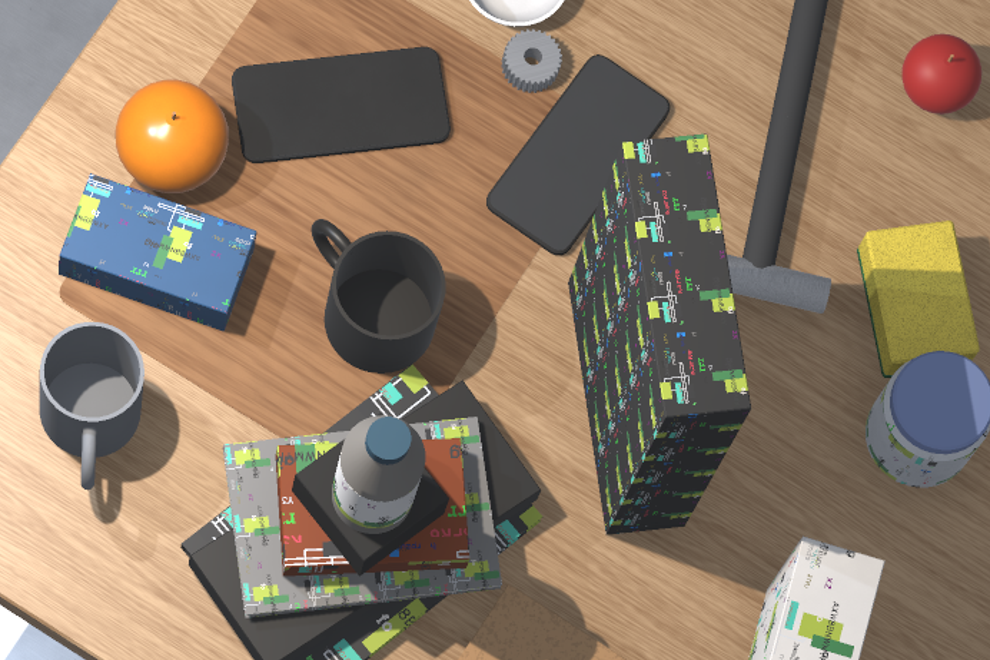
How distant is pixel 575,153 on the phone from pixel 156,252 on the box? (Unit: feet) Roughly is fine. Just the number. 1
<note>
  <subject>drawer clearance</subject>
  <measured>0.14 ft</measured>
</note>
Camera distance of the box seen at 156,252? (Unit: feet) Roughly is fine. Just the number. 10
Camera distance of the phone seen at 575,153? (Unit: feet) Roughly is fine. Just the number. 11
